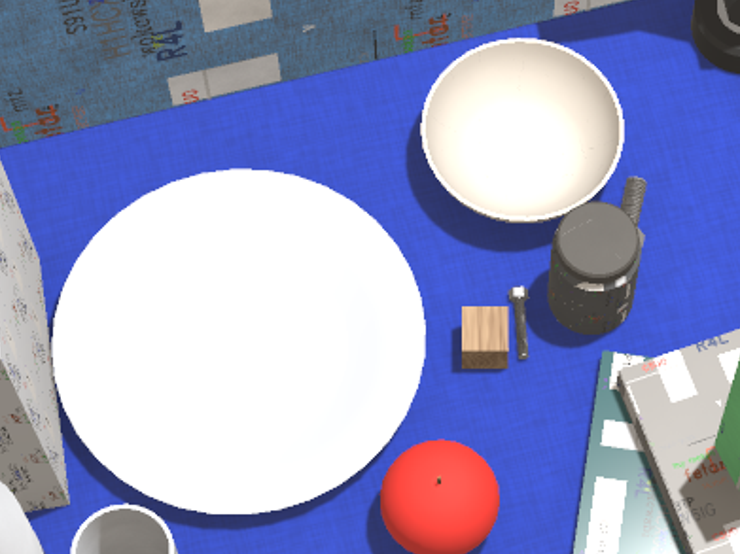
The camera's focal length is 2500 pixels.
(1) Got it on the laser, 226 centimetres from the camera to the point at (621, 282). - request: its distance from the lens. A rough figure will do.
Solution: 226 centimetres
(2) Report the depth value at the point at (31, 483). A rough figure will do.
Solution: roughly 225 centimetres
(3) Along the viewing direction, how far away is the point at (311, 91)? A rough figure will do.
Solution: roughly 248 centimetres
